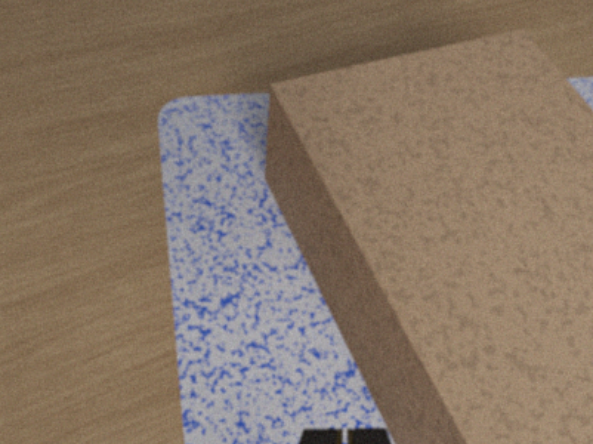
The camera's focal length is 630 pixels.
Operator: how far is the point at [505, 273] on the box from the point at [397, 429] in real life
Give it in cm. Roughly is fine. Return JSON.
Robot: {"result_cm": 7}
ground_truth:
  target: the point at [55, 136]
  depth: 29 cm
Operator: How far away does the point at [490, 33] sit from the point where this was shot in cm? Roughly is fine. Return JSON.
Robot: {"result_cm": 36}
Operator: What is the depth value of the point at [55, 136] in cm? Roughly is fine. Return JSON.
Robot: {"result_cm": 29}
